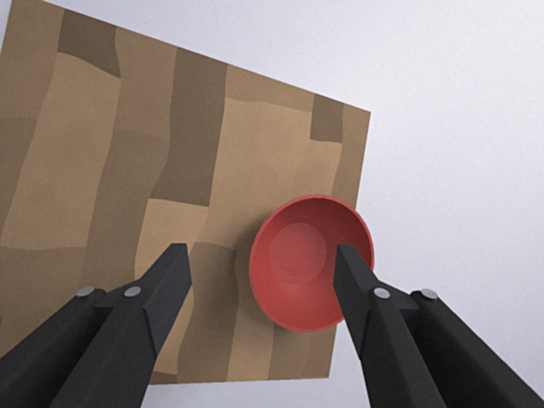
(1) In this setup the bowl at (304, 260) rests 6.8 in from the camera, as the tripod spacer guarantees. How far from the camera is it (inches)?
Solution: 6.8 in
